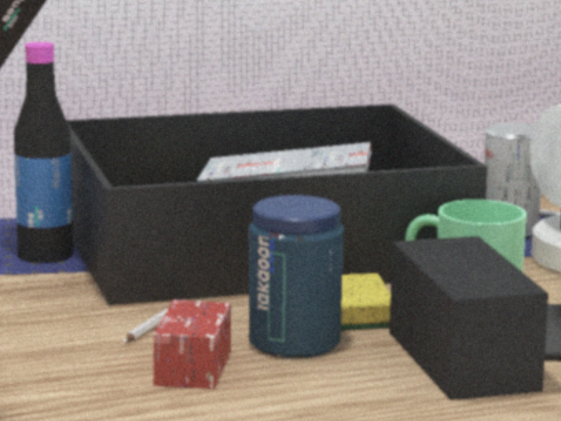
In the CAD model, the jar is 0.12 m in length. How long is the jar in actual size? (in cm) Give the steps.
Actual span = 12.0 cm (given)
Answer: 12.0 cm
